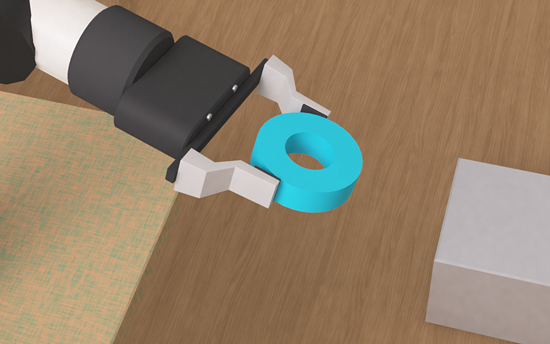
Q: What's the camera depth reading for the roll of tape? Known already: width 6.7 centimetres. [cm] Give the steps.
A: True span ≈ 6.7 cm (as stated)
Edges: (254, 143), (356, 181)
Apparent span = √((356 - 254)² + (181 - 143)²) = 109 px
Focal length ≈ 1010 px
Distance from the camera = focal length · true span / apparent span = 1010 · 6.7 / 109 = 62.1 cm
